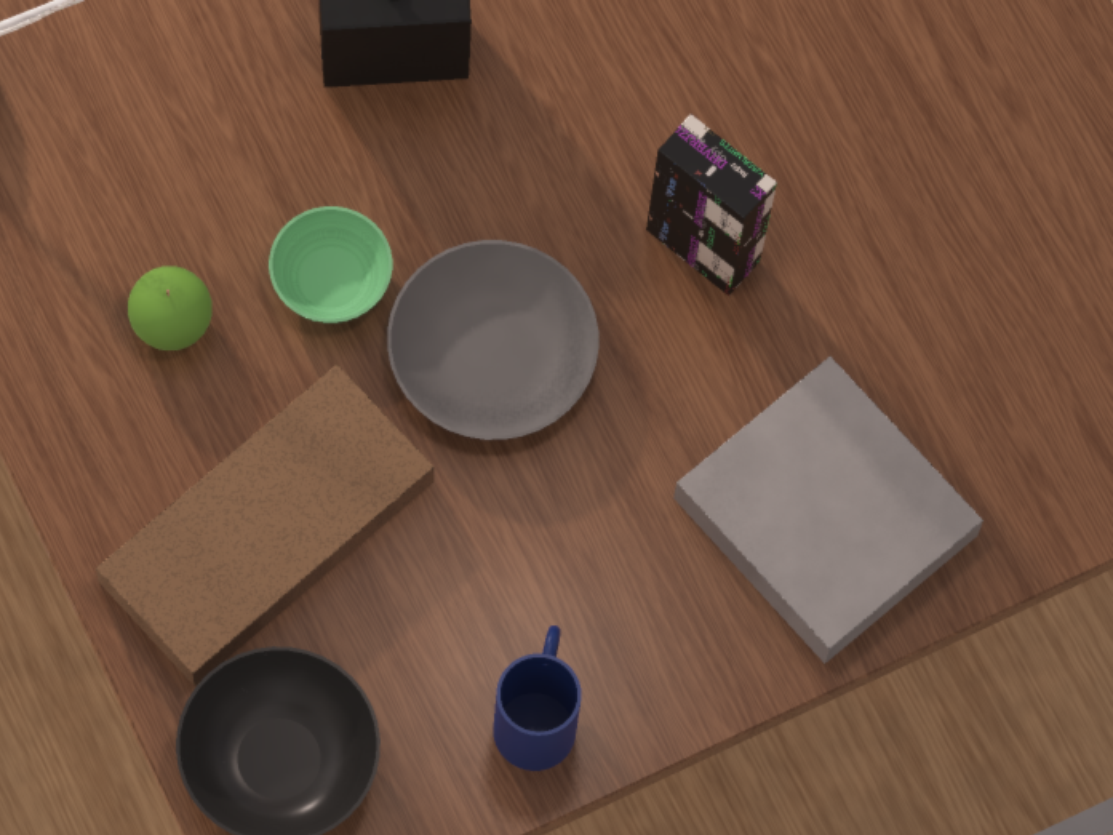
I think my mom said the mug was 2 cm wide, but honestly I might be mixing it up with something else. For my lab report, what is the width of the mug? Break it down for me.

Depth ≈ 385.1 cm
Edges: (496, 693), (579, 701)
Size in pixels = √((579 - 496)² + (701 - 693)²) = 83 px
Focal length ≈ 4880 px
Actual size = depth · size in pixels / focal length = 385.1 · 83 / 4880 = 6.5 cm
